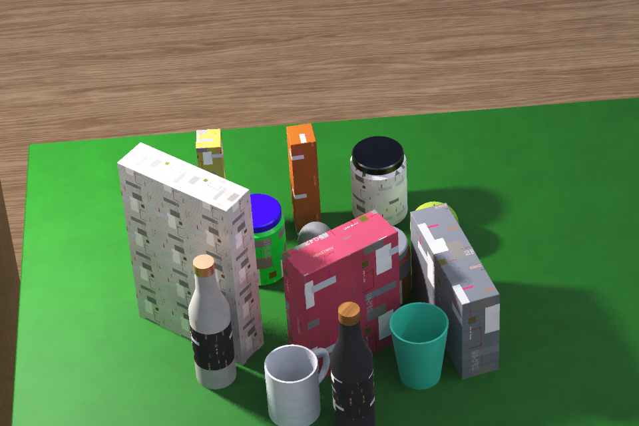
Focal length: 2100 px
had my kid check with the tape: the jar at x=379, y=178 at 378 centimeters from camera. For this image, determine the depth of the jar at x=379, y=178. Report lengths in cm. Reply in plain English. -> You said it's 378 centimeters.
